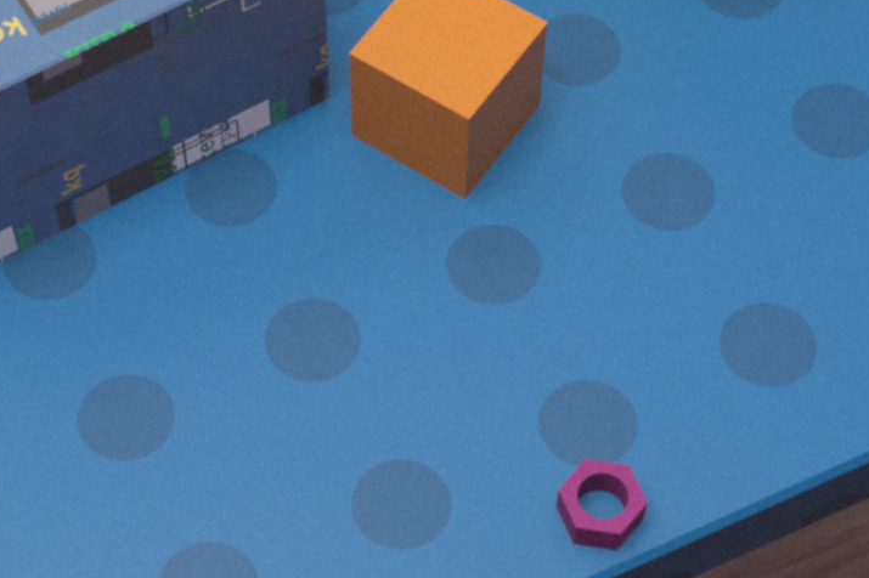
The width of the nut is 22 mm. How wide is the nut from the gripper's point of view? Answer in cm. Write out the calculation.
Physical size ≈ 2.2 cm, as given
Answer: 2.2 cm
